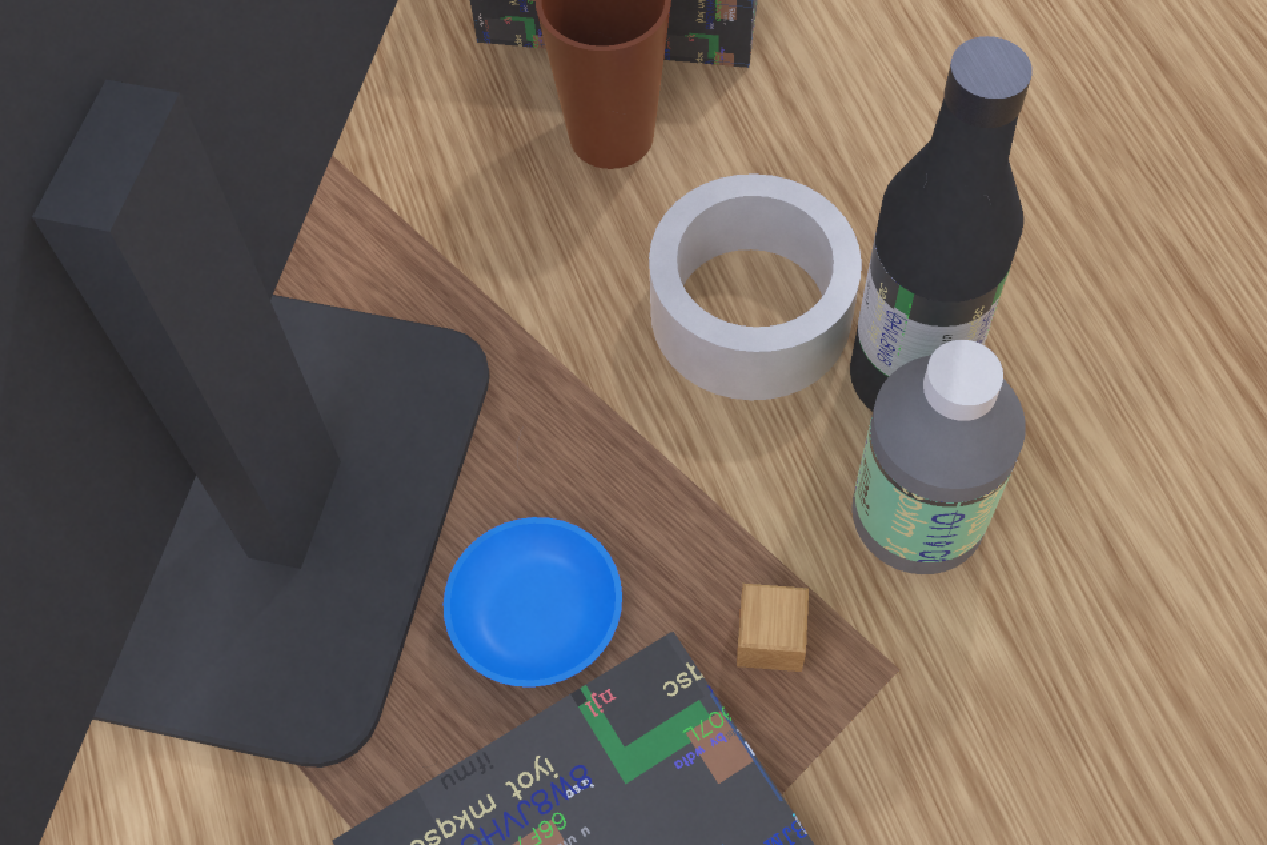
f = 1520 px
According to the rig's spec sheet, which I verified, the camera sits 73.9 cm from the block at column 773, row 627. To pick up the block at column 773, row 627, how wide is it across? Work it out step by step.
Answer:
Depth ≈ 73.9 cm (your figure)
Endpoints: (740, 625), (807, 630)
Size in pixels = sqrt((807 - 740)^2 + (630 - 625)^2) = 67 px
Real size = depth * size in pixels / focal length = 73.9 * 67 / 1520 = 3.3 cm
